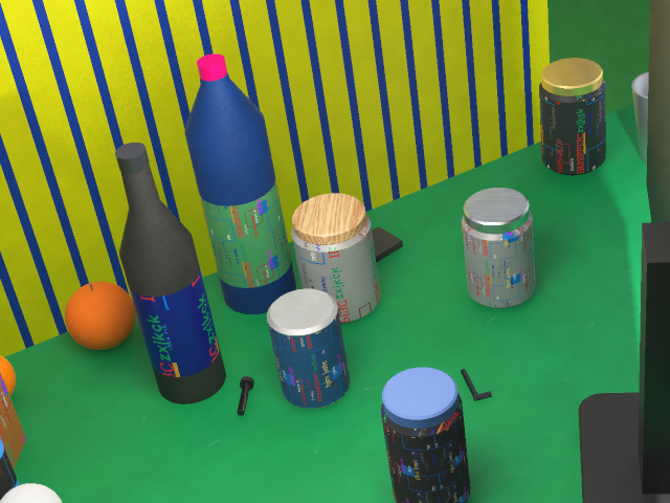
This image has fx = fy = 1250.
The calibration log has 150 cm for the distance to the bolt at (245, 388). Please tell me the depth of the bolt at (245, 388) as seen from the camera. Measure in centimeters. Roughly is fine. 150 cm
